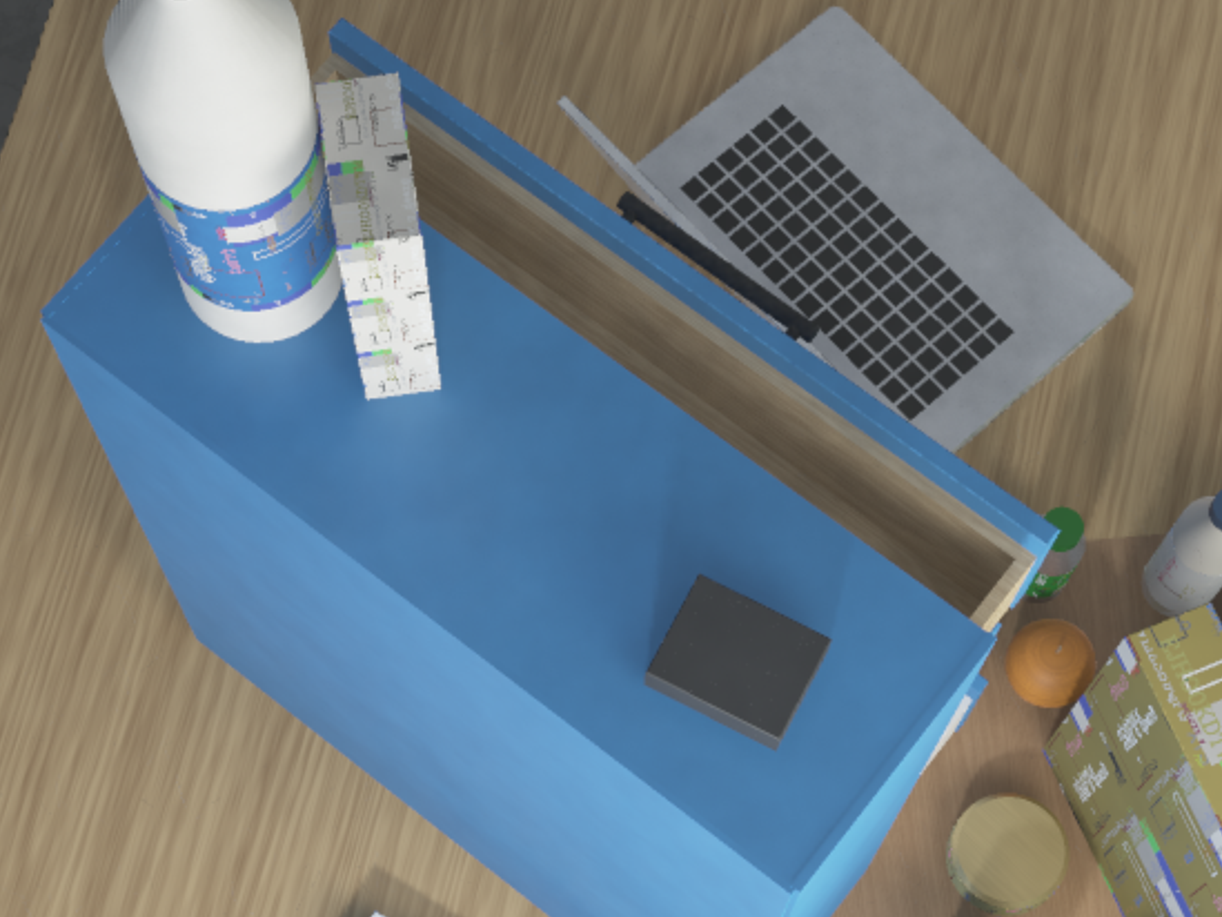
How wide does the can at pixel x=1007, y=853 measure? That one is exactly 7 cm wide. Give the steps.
True size = 7.0 cm, as given
Answer: 7.0 cm
